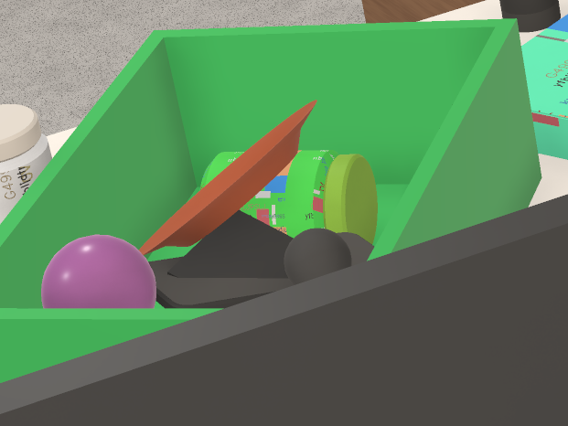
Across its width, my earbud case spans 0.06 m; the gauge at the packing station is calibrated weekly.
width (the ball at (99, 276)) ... 0.06 m
